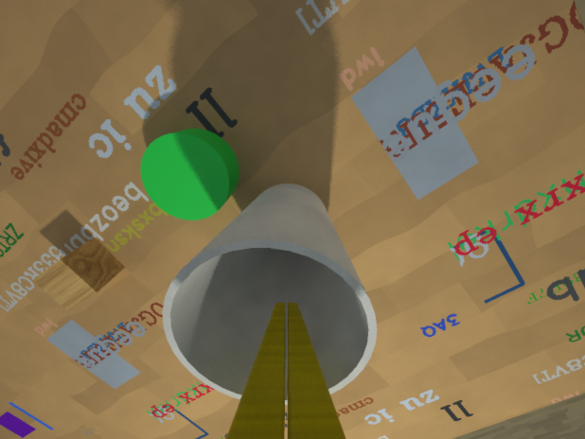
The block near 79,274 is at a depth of 7.7in.
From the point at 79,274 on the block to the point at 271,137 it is 6.4in.
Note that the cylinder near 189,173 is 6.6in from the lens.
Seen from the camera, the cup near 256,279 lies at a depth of 7in.
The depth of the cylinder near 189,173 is 6.6in.
